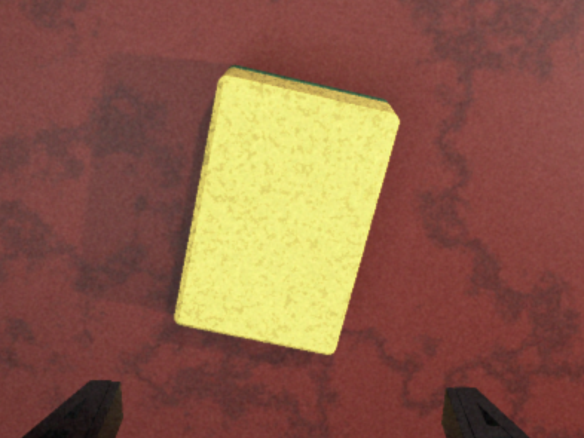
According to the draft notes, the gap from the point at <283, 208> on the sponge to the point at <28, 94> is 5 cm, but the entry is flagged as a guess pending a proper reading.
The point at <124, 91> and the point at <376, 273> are 11 cm apart.
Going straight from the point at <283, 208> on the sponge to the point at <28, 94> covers 10 cm.
